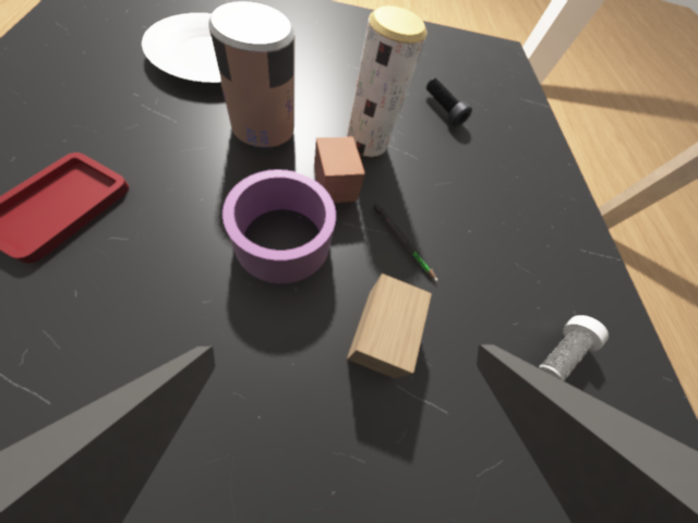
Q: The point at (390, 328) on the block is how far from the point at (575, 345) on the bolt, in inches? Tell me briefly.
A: Roughly 7.1 in in a straight line.
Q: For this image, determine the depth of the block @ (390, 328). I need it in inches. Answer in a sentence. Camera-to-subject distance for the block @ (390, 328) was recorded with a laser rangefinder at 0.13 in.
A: 0.13 in can't be right. It looks like about 8.5 in.
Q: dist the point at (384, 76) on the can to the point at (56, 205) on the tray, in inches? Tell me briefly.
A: ~12.7 in
